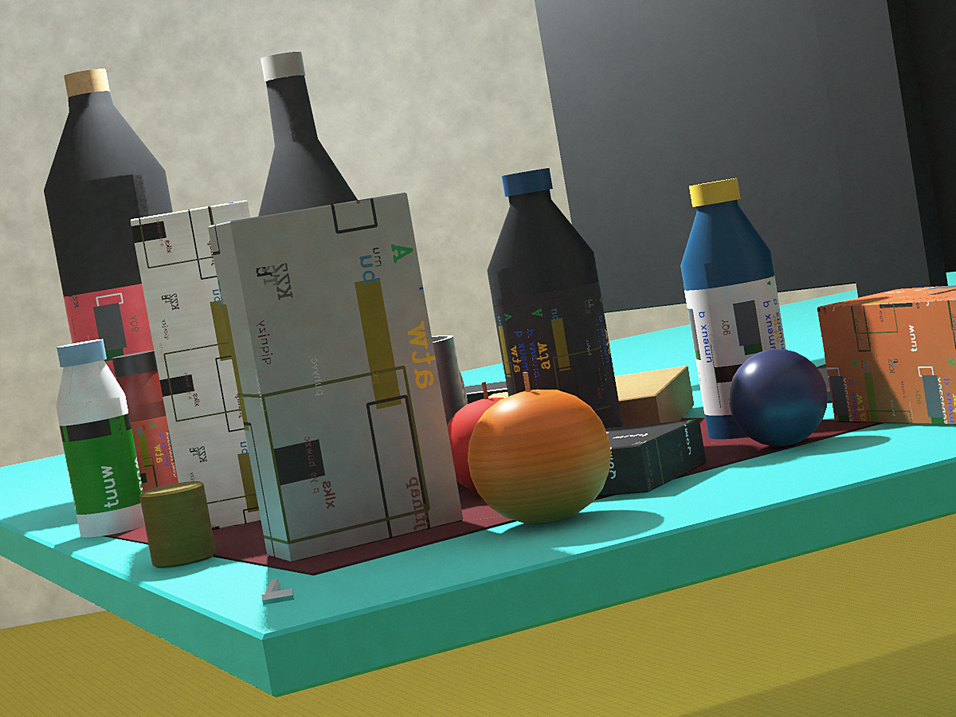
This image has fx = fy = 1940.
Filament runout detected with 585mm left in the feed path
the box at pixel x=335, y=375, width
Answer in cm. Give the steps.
Depth: about 104.1 cm
Edge pixels: (238, 395), (435, 360)
Size in pixels = sqrt((435 - 238)^2 + (395 - 360)^2) = 200 px
Physical size = depth * size in pixels / focal length = 104.1 * 200 / 1940 = 10.7 cm
